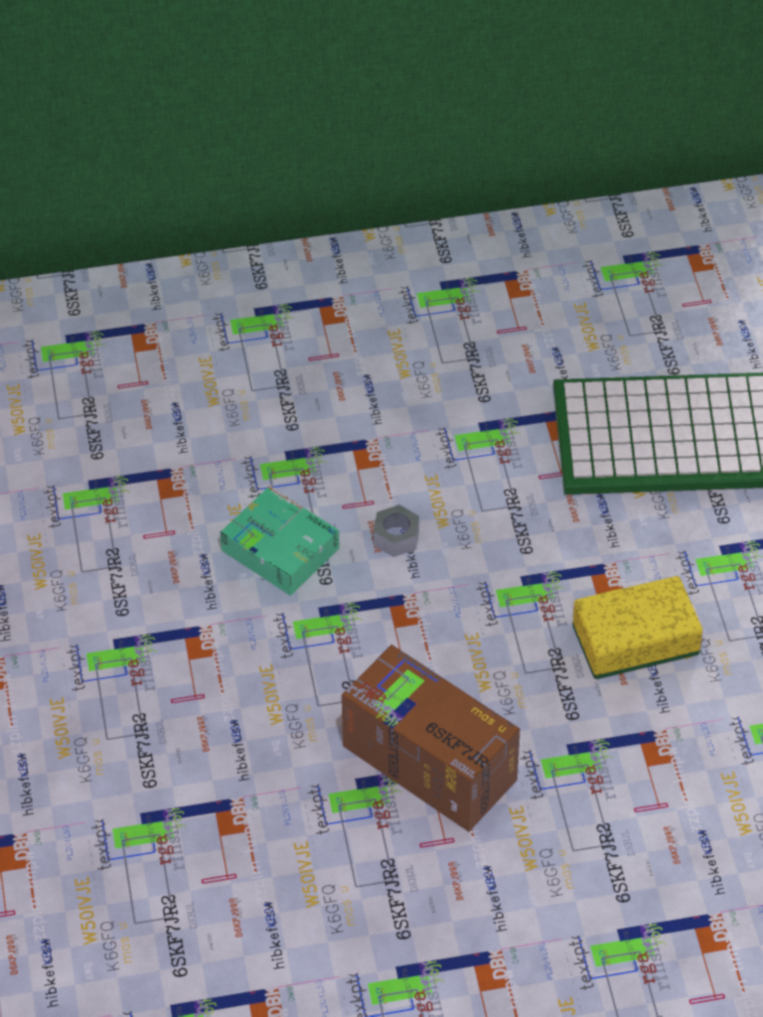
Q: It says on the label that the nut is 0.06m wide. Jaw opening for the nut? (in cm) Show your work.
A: True size = 6.0 cm, as given
There's nothing to calculate: the width is 6.0 cm.
